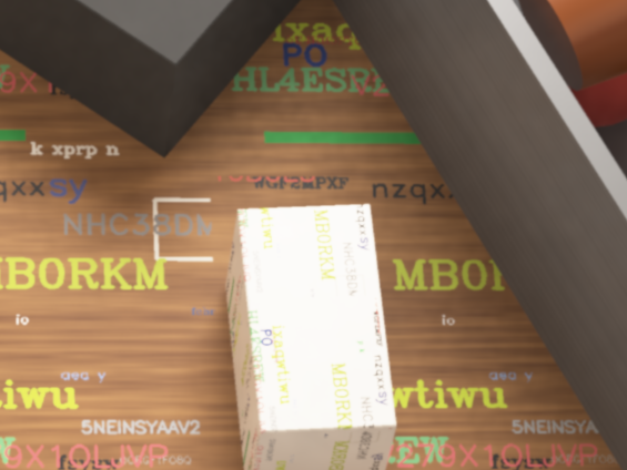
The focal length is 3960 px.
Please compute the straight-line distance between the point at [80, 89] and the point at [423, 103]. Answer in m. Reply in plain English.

0.17 meters

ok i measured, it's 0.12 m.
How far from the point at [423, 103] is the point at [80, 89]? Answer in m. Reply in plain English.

I get 0.12 meters.

